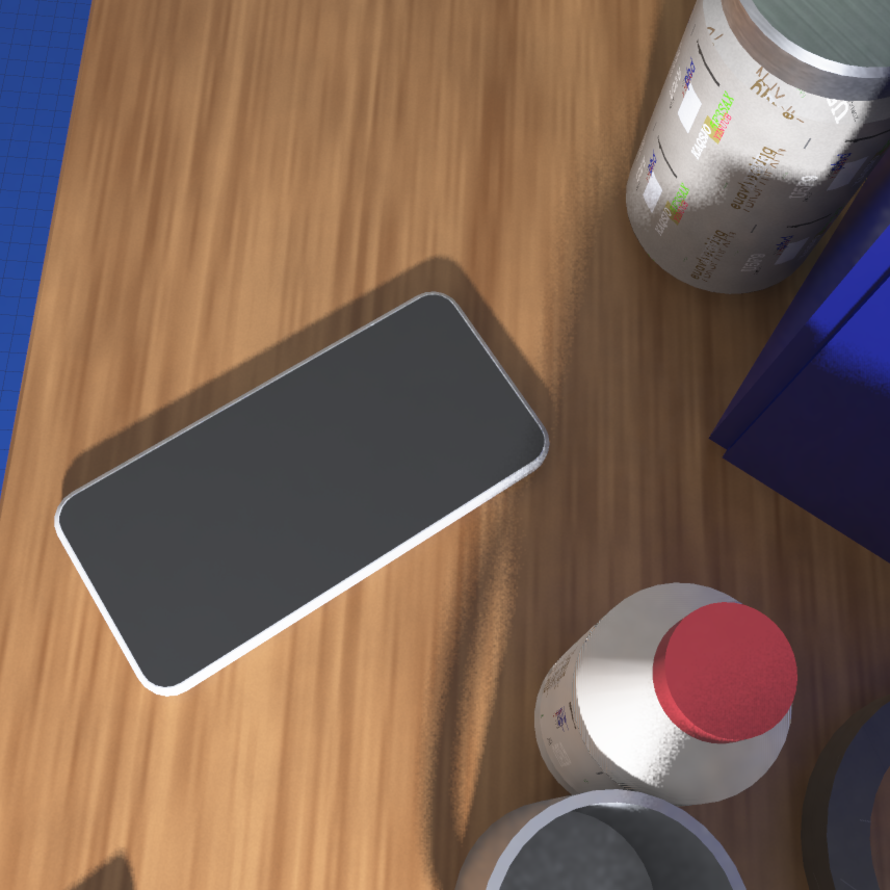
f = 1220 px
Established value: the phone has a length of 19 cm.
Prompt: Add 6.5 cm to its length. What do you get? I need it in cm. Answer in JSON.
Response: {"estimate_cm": 25.5}

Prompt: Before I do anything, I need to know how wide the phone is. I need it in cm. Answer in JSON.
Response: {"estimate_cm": 9.2}

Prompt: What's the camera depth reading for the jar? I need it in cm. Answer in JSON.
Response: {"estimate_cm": 40.7}

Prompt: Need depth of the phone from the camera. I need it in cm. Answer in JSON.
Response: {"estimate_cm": 49.6}

